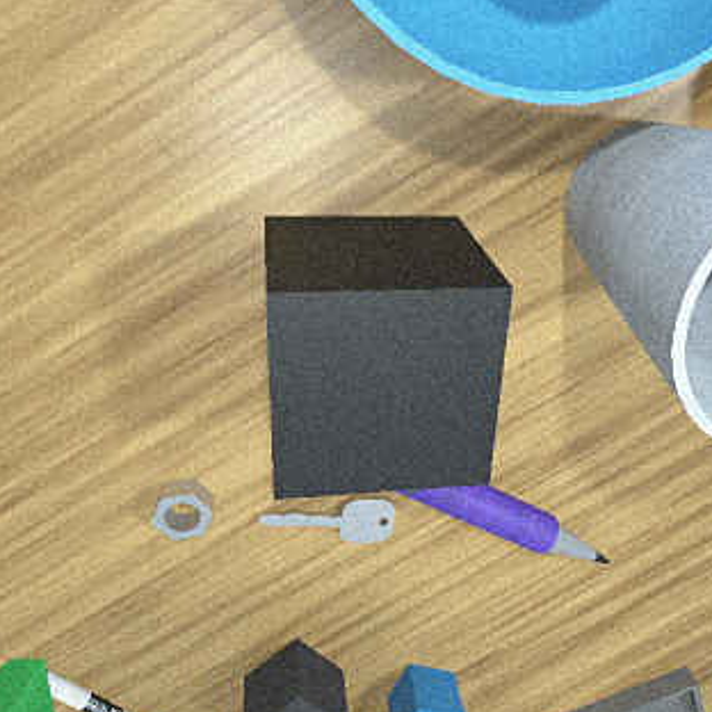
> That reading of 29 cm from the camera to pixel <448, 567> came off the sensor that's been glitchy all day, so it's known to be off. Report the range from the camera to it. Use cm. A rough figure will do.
32 cm
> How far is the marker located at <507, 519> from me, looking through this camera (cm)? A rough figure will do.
29 cm
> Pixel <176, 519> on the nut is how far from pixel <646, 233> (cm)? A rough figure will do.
20 cm
